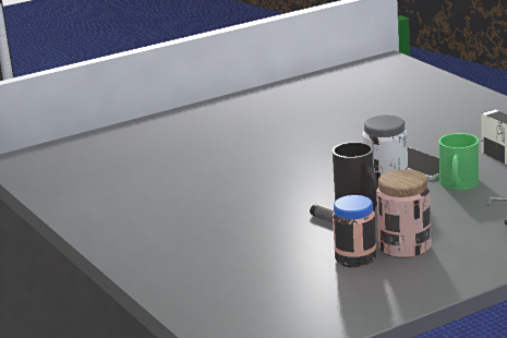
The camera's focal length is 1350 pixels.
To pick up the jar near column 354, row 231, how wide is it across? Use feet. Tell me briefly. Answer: Approximately 0.2 feet.
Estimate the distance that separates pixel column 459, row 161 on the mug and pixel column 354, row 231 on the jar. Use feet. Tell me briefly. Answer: roughly 1.1 feet
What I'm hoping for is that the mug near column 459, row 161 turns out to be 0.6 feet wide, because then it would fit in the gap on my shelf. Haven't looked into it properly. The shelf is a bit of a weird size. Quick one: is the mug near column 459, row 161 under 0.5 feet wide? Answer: yes
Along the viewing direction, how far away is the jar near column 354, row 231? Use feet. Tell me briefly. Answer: The depth is 6.6 feet.
